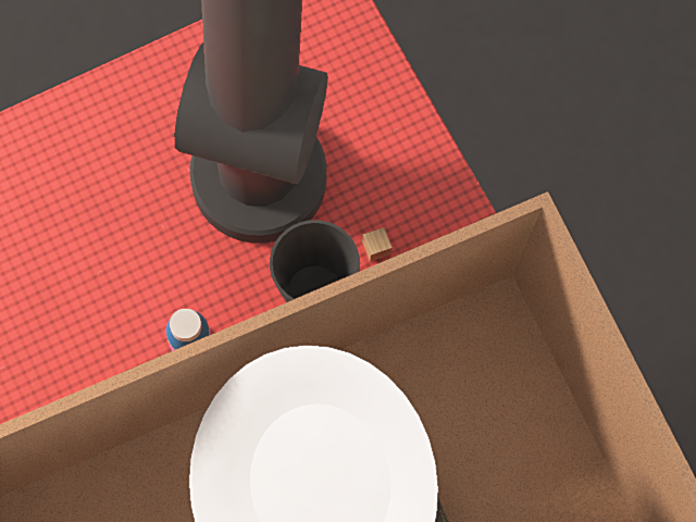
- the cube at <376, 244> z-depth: 1.55 meters
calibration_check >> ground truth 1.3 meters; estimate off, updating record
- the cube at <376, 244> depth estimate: 1.3 meters
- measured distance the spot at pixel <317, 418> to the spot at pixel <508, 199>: 1.07 meters
